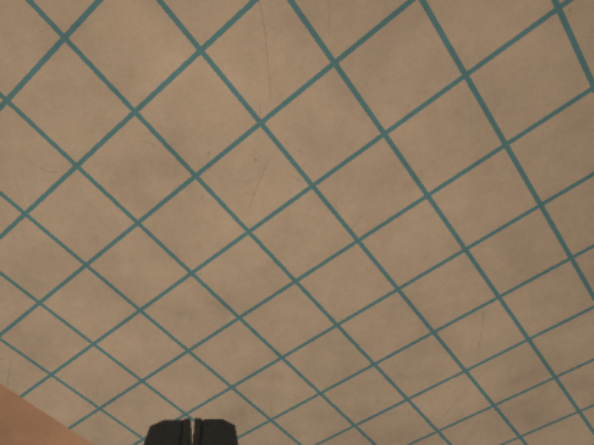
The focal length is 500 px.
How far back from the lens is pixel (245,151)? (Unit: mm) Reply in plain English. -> The z-distance from the camera to pixel (245,151) is 296 mm.
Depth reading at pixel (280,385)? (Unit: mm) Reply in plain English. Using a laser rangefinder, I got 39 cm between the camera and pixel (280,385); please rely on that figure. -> The camera sees pixel (280,385) at a depth of 390 mm.
